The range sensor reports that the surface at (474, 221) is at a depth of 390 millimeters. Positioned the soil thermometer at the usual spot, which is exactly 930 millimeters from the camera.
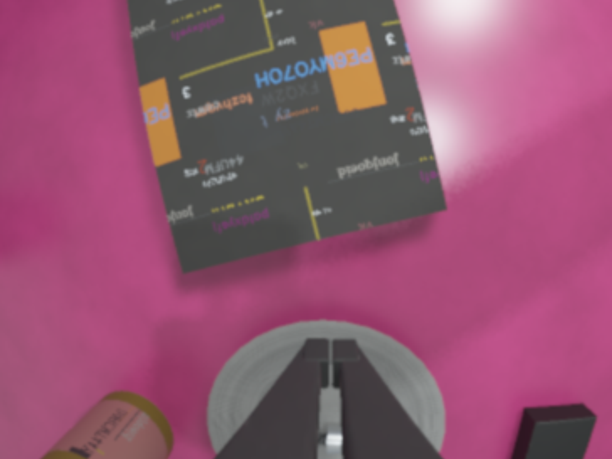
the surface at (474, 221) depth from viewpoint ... 390 millimeters.
